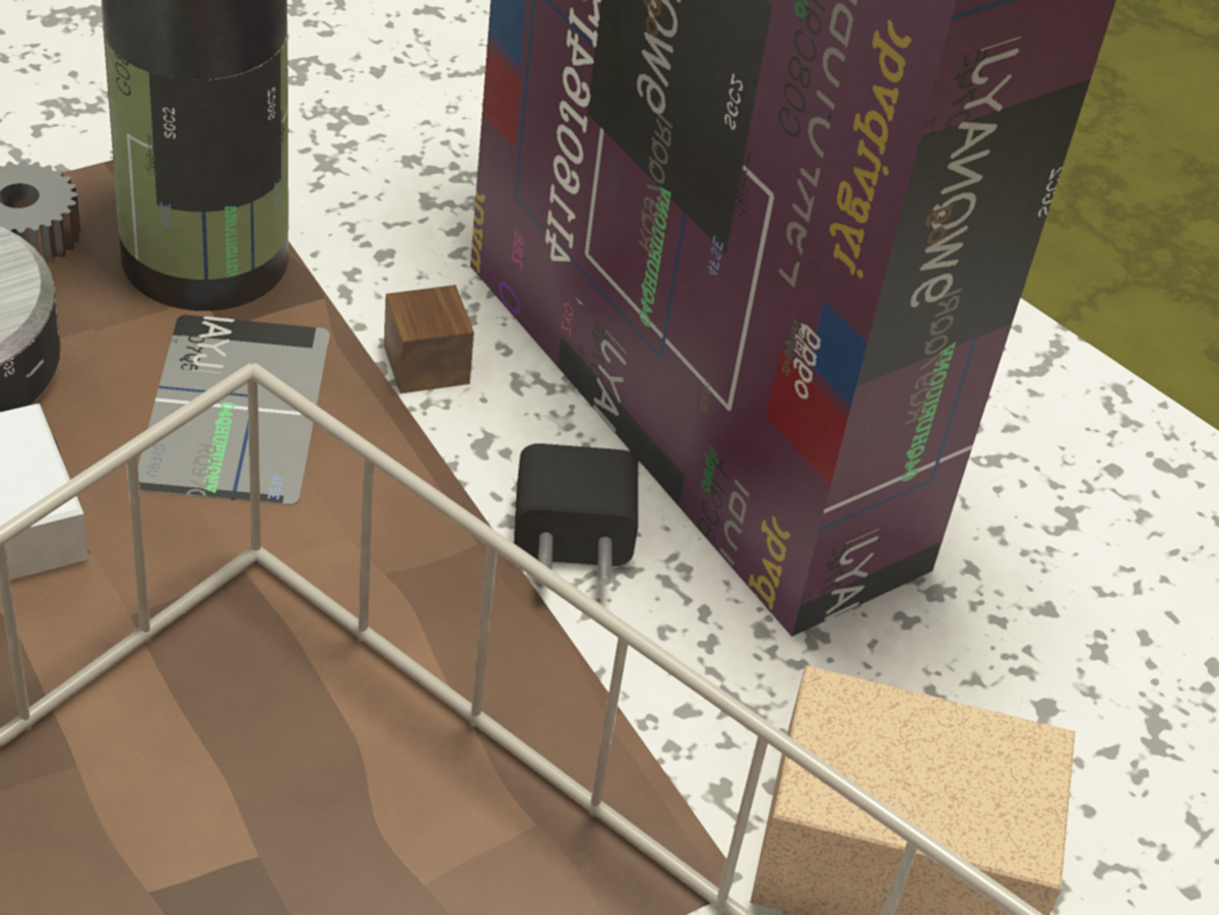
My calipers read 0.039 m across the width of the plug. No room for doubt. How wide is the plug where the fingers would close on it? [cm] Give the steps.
Real size: about 3.9 cm, as given
Answer: 3.9 cm
